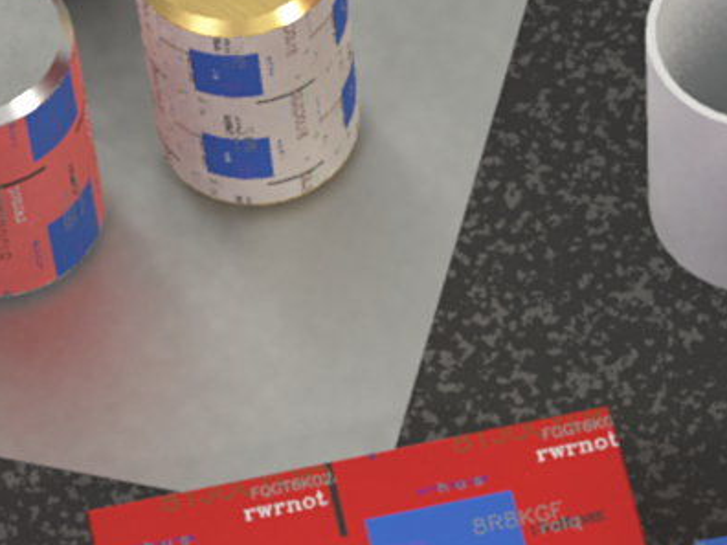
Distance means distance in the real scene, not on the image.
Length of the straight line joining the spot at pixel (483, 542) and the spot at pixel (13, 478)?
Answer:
0.19 m
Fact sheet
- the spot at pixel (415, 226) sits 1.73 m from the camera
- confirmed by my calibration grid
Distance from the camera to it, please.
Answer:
1.73 m
